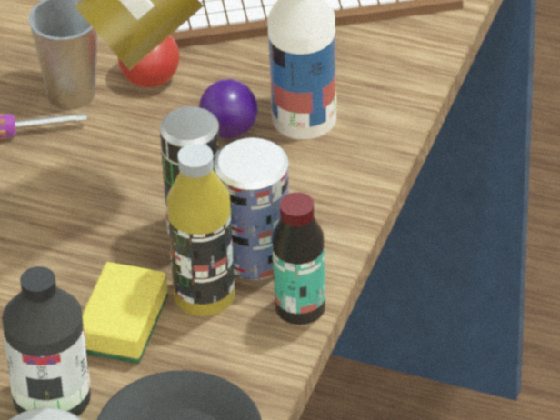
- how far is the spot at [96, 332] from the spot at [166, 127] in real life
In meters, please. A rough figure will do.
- 0.2 m
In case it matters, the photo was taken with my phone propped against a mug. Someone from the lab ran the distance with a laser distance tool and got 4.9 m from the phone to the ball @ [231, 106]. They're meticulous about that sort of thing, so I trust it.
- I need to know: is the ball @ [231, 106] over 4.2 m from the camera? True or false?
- true
